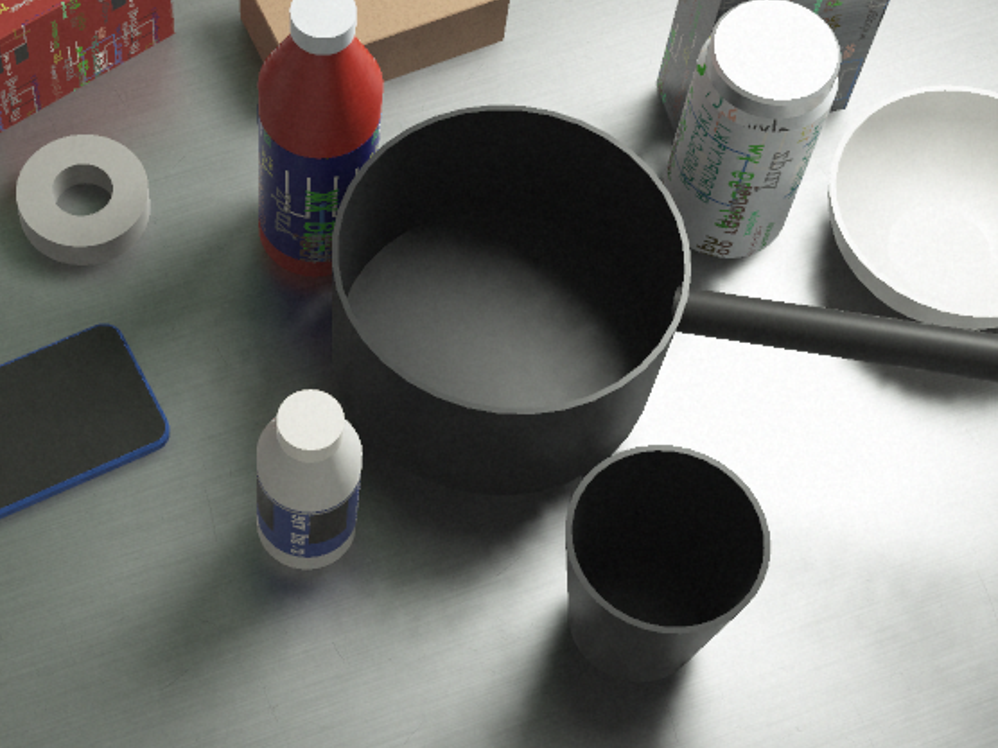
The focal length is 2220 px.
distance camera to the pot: 1141 millimetres
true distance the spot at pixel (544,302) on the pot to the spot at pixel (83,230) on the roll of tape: 240 millimetres
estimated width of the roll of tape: 68 millimetres
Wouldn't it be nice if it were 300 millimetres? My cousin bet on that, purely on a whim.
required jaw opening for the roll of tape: 68 millimetres
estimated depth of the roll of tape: 1142 millimetres
